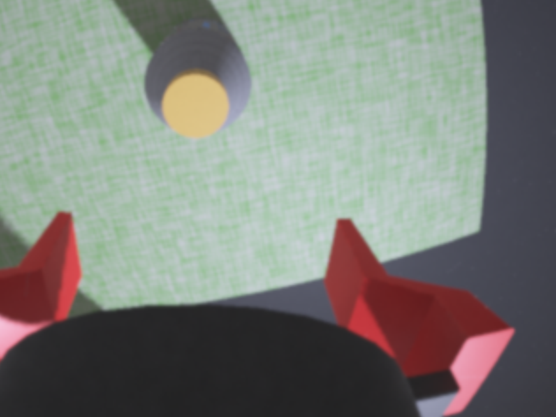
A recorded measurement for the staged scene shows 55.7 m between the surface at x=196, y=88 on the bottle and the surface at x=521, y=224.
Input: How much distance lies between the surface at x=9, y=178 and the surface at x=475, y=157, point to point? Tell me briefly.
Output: Around 17.5 inches, point to point.
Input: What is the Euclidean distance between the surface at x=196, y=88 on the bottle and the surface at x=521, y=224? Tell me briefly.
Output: That 55.7 m doesn't fit this picture. I'd estimate 55.7 inches.
